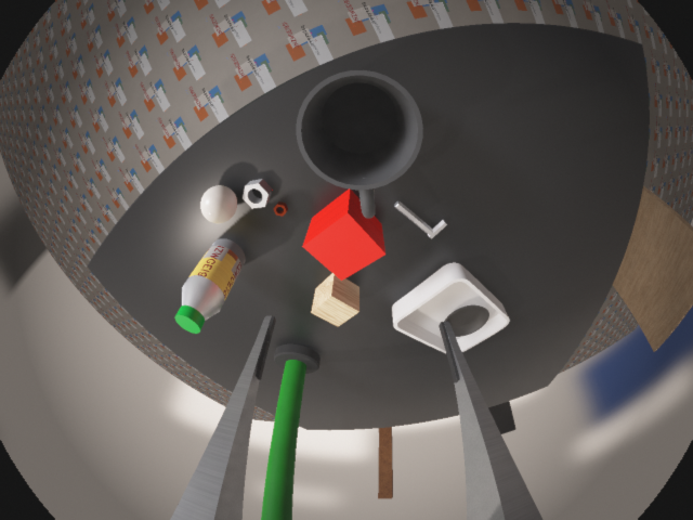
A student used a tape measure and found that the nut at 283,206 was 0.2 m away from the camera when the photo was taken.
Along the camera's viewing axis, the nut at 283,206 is 0.2 m out.
